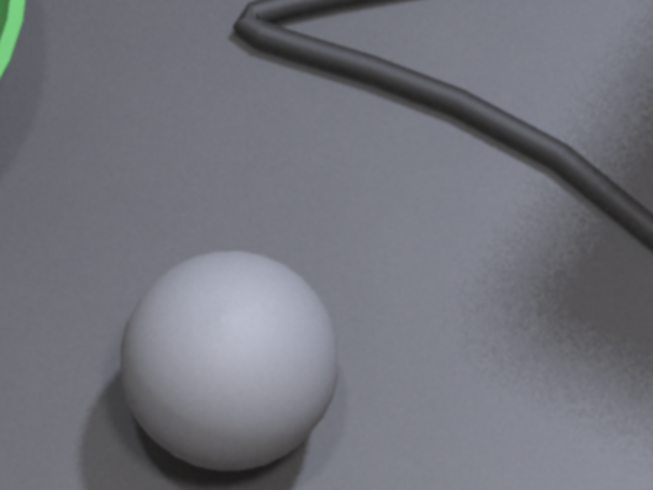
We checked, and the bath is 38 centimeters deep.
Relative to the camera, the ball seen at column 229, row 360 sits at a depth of 60.4 centimeters.
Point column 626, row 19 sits 67.9 centimeters from the camera.
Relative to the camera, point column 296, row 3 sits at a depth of 67.5 centimeters.
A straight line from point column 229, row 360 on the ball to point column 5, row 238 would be 7.7 centimeters long.
